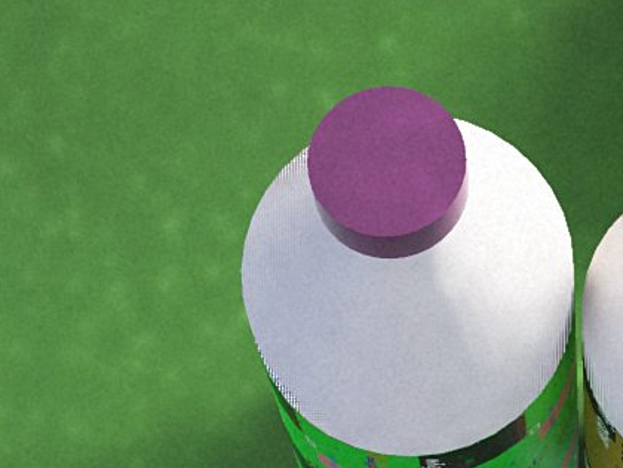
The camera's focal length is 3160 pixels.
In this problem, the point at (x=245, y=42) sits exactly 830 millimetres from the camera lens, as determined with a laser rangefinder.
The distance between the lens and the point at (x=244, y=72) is 827 millimetres.
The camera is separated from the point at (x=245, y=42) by 830 millimetres.
